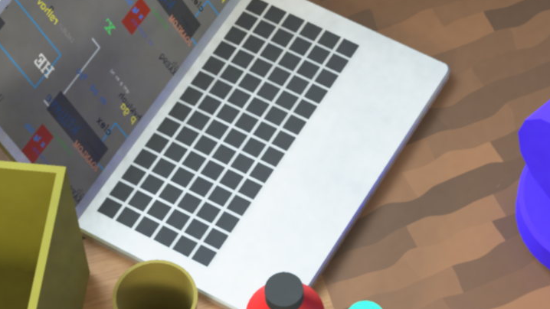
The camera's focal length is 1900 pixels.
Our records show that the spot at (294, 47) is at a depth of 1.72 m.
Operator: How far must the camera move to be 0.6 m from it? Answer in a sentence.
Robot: Going by the figure you gave, it's 1.12 m.
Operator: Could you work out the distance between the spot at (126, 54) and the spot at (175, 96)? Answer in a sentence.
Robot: I get 0.06 m.
